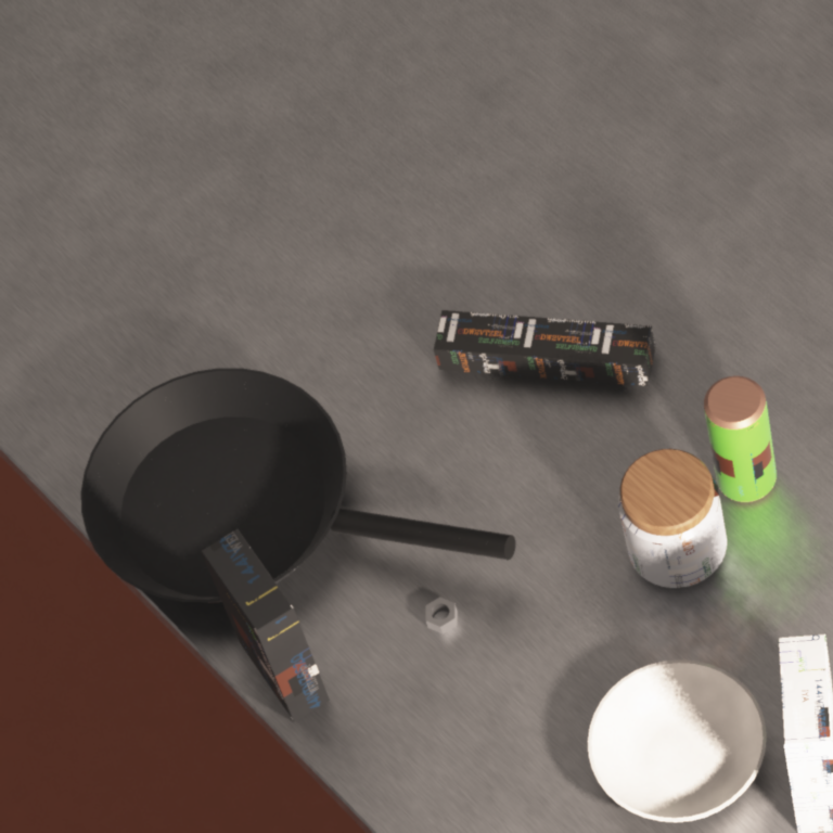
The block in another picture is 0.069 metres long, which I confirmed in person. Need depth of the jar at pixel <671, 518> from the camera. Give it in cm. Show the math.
Physical size ≈ 12.5 cm
Edge pixels: (659, 449), (683, 586)
Size in the image = sqrt((683 - 659)^2 + (586 - 449)^2) = 139 px
Focal length ≈ 3640 px
Distance = focal length * physical size / size in the image = 3640 * 12.5 / 139 = 327.3 cm
